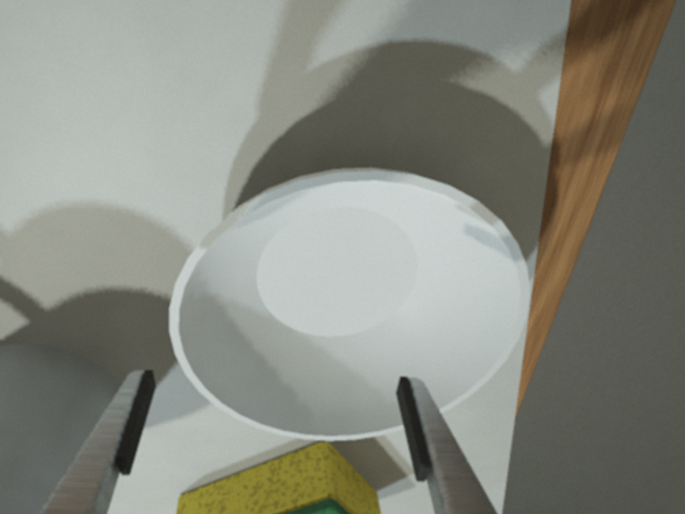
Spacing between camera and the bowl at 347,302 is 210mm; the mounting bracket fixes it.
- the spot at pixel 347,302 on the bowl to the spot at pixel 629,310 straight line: 1534mm
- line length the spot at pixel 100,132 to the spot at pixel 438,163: 123mm
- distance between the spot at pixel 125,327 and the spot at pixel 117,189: 71mm
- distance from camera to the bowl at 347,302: 210mm
